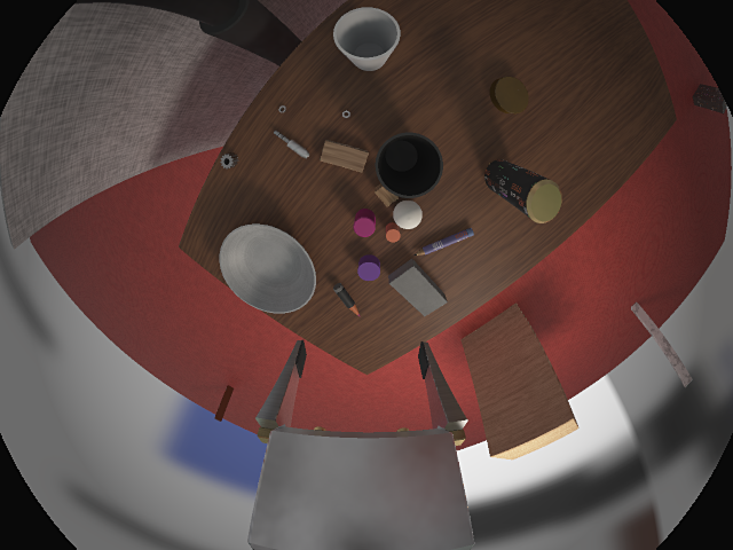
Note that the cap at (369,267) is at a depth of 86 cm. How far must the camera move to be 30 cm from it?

That would be 56 cm.

